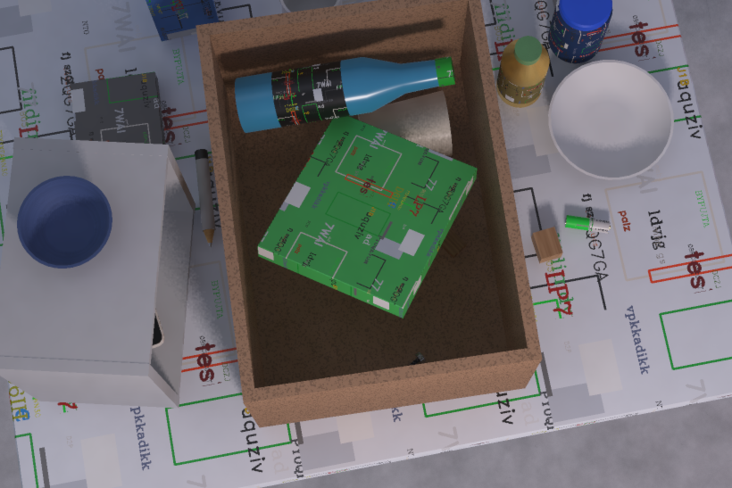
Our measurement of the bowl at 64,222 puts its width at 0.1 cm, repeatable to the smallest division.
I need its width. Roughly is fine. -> I think there's been a mix-up: it looks like 0.1 m, not 0.1 cm.
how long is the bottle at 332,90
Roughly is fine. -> 0.2 m
